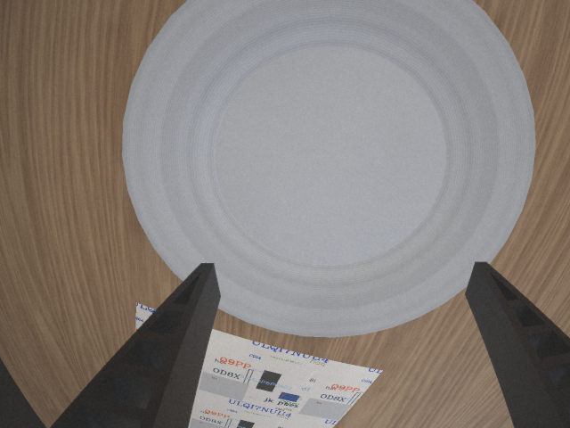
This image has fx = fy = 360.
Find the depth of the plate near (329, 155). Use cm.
18.7
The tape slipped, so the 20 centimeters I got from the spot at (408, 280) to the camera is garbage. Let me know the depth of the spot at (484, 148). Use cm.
16.8
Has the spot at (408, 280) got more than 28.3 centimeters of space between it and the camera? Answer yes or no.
no
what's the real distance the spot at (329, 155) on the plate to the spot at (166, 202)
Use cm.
9.5
